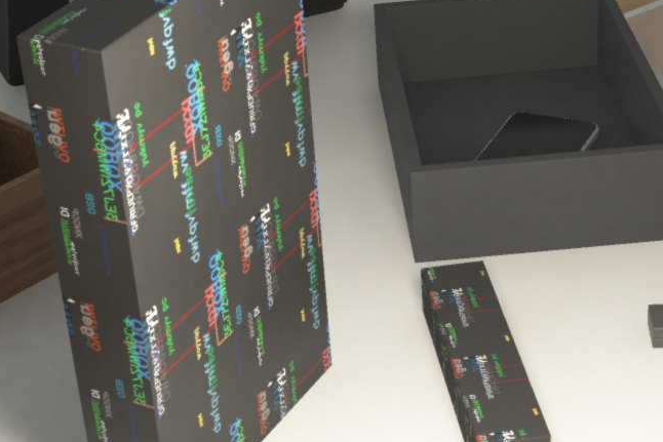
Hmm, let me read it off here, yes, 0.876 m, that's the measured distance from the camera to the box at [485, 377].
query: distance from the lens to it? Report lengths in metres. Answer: 0.876 m
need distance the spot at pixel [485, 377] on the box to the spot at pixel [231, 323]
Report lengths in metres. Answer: 0.137 m
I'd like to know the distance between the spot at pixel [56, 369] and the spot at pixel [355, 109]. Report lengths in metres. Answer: 0.344 m
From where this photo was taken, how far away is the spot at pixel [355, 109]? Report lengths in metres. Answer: 1.212 m
